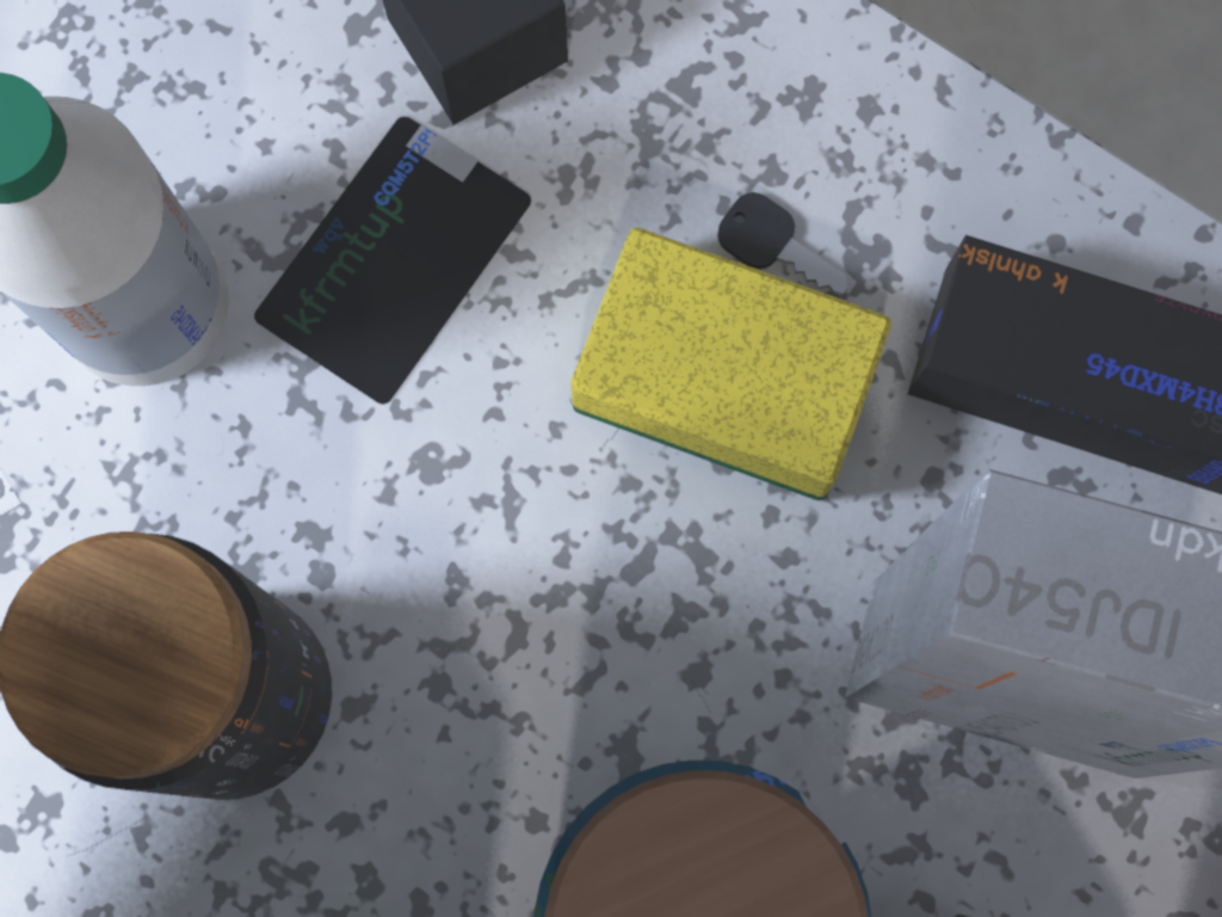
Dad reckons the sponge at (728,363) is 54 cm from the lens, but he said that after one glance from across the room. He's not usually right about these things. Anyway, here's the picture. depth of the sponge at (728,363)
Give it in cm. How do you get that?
Real size ~ 6.1 cm
Opposite edges: (694, 455), (760, 271)
Size in pixels = sqrt((760 - 694)**2 + (455 - 271)**2) = 195 px
Focal length ~ 1810 px
Distance = focal length * real size / size in pixels = 1810 * 6.1 / 195 = 56.6 cm
